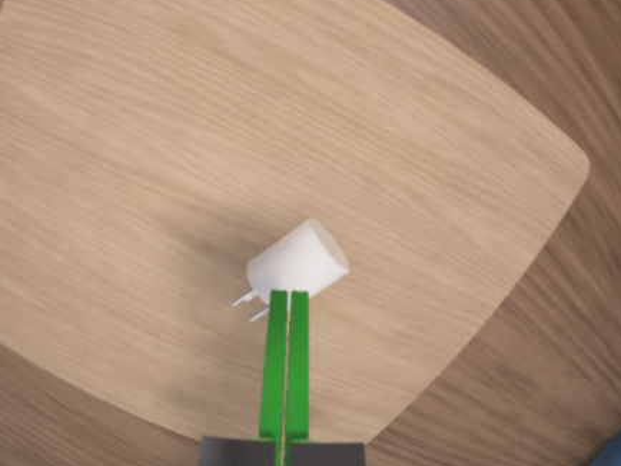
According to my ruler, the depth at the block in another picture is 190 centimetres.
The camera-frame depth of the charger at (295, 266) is 17.9 centimetres.
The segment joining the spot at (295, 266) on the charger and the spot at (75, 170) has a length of 12.7 centimetres.
